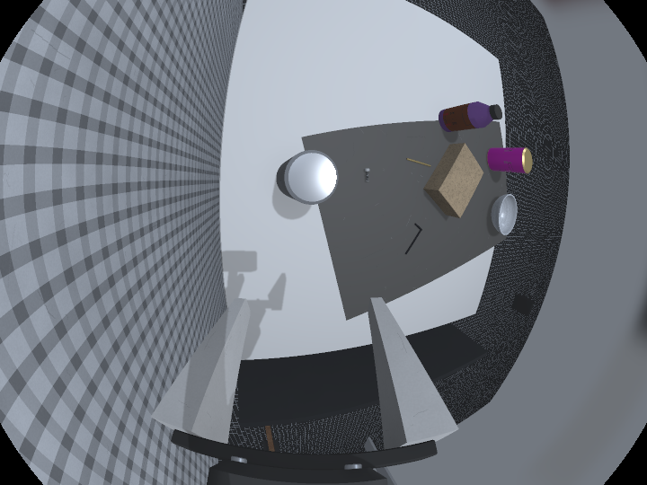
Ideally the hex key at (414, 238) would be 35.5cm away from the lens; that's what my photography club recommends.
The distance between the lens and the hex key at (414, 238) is 47.4cm.
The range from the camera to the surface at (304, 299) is 43.8cm.
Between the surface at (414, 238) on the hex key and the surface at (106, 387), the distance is 52.4cm.
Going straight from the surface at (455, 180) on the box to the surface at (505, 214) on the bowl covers 31.9cm.
